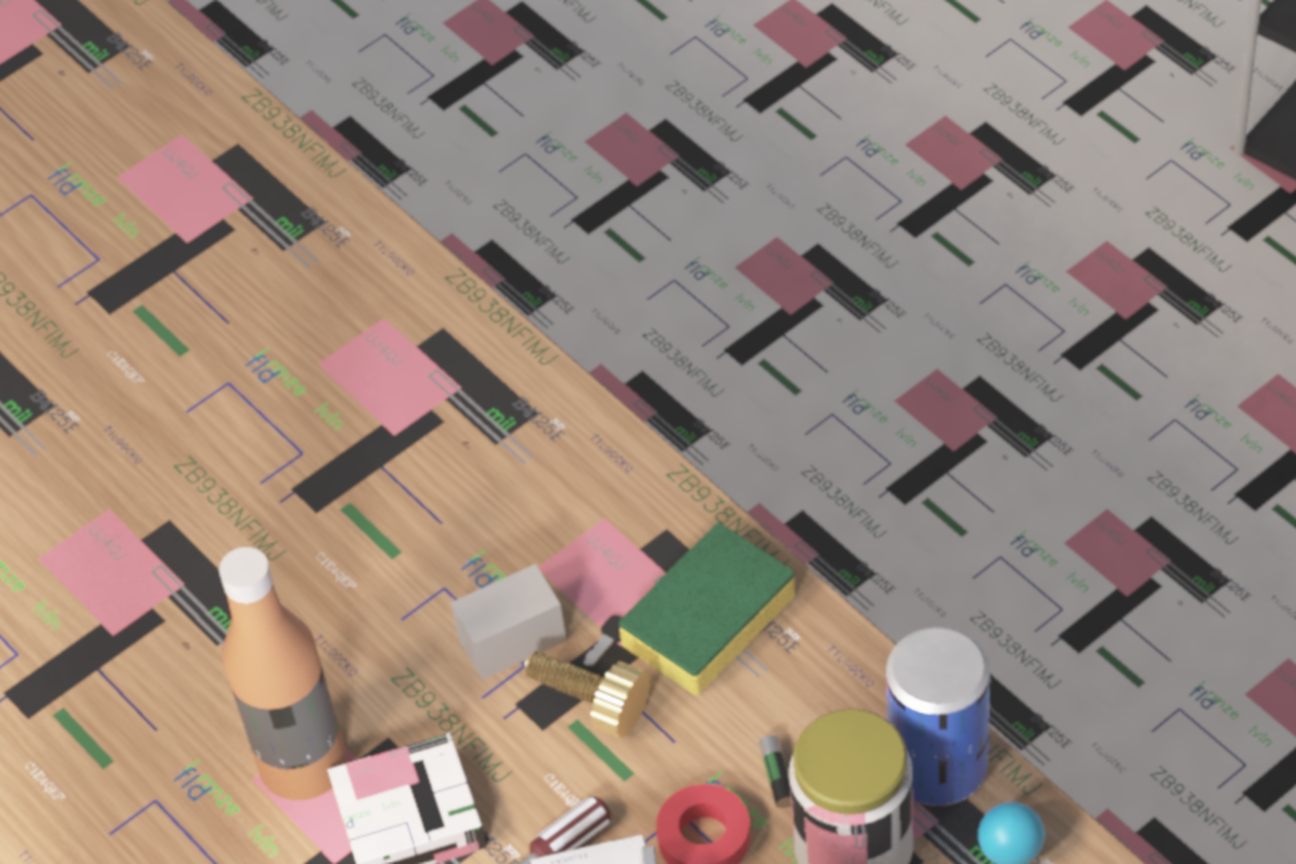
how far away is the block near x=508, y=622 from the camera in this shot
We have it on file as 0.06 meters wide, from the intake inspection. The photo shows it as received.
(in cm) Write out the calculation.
Real size = 6.0 cm (as stated)
Edge pixels: (461, 643), (557, 599)
Size in pixels = sqrt((557 - 461)^2 + (643 - 599)^2) = 106 px
Focal length: about 3370 px
Distance from the camera = focal length * real size / size in pixels = 3370 * 6.0 / 106 = 190.8 cm
